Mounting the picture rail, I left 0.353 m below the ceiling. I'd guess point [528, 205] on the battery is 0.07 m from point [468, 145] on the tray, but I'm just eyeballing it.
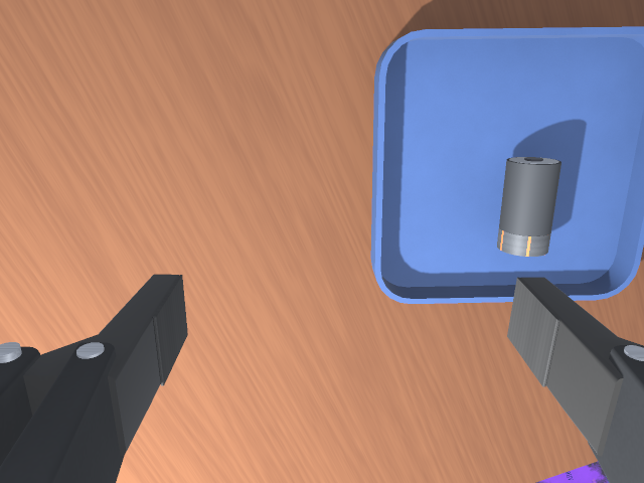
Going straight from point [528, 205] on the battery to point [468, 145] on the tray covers 0.057 m.
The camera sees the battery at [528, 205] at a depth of 0.306 m.
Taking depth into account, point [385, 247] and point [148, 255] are 0.172 m apart.
